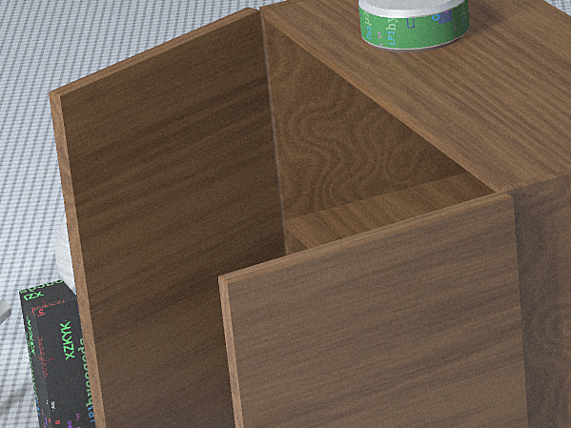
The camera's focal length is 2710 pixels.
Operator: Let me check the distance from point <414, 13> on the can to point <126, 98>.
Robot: 0.24 m
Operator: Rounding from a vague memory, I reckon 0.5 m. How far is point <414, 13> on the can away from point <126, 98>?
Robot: 0.24 m
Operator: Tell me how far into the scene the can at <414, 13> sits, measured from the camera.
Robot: 2.08 m
